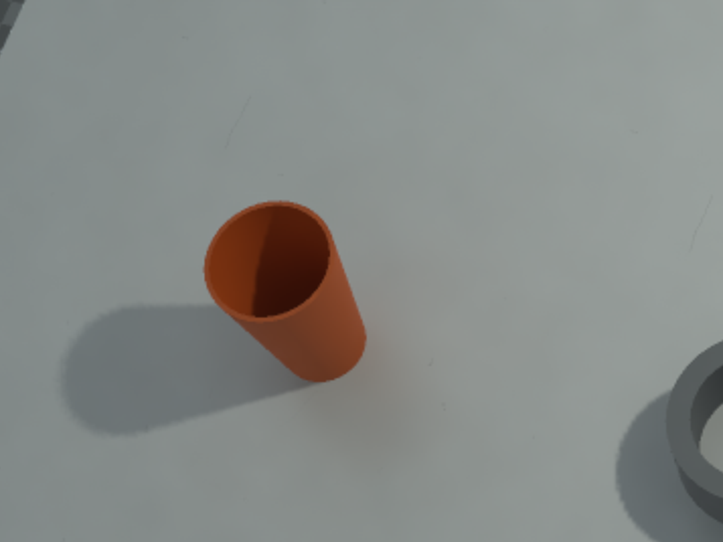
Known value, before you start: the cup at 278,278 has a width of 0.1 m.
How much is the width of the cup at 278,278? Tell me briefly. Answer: 0.1 m
